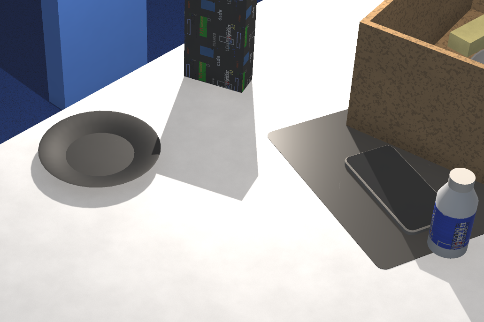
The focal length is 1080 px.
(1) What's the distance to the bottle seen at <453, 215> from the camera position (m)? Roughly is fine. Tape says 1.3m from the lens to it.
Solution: 1.3m.
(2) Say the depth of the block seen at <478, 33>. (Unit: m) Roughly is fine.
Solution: Roughly 1.7m.
